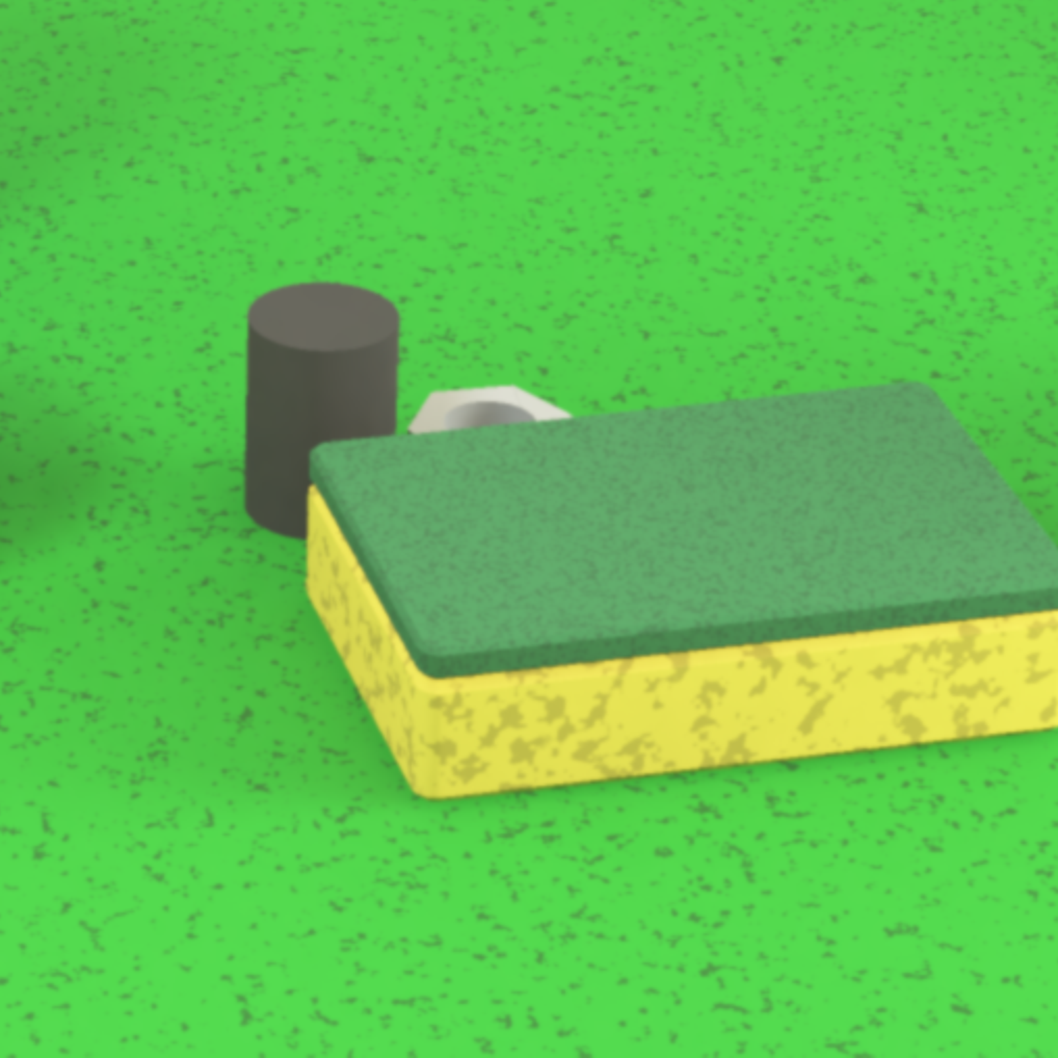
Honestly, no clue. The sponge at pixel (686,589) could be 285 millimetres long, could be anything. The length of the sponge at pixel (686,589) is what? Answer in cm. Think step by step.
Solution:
Distance from the camera ~ 94.5 cm
Edge pixels: (326, 627), (1056, 551)
Apparent span = sqrt((1056 - 326)**2 + (627 - 551)**2) = 734 px
Focal length ~ 5760 px
Physical span = distance from the camera * apparent span / focal length = 94.5 * 734 / 5760 = 12.0 cm
